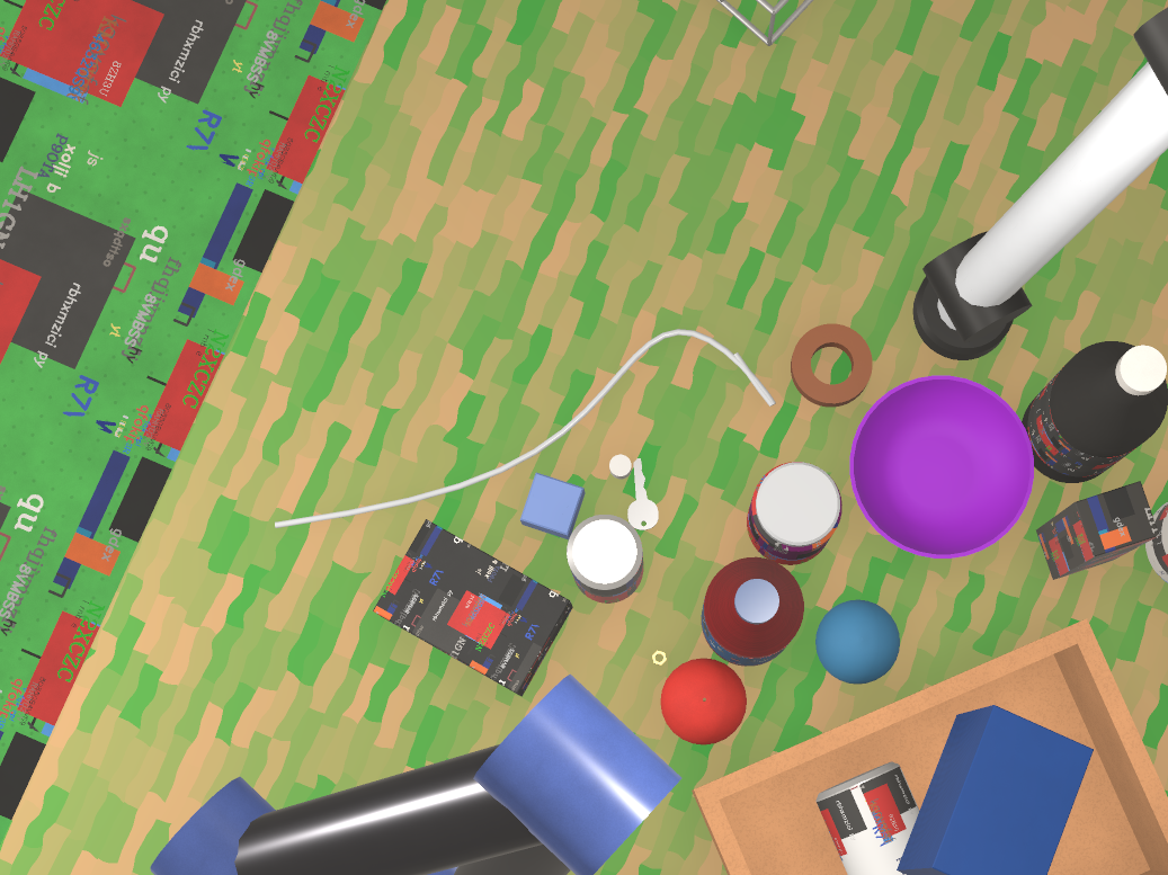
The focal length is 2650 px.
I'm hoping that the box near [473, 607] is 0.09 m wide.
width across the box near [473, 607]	0.08 m
